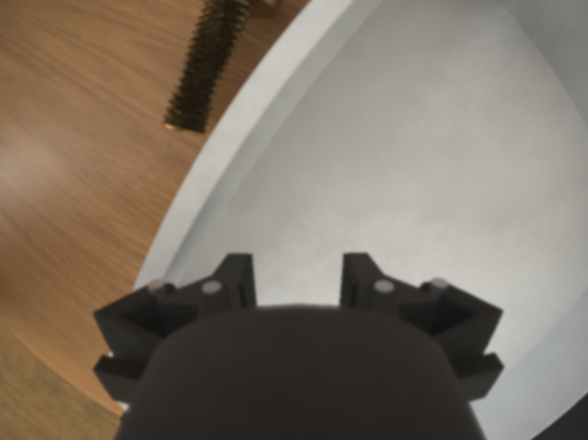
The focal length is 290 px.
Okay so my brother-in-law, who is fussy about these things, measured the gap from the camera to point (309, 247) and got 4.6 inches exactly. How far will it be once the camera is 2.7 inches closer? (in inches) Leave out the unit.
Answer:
1.9
